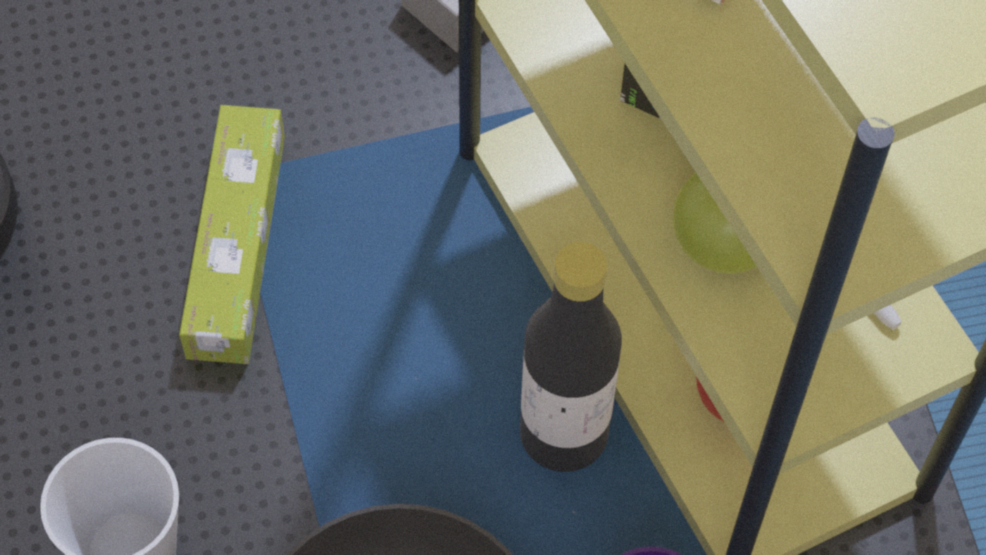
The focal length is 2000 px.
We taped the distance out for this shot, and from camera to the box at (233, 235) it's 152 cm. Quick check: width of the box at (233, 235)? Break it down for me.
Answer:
Distance from the camera ≈ 152.0 cm (as stated)
Endpoints: (198, 228), (268, 239)
Apparent span = √((268 - 198)² + (239 - 228)²) = 71 px
Actual span = distance from the camera · apparent span / focal length = 152.0 · 71 / 2000 = 5.4 cm
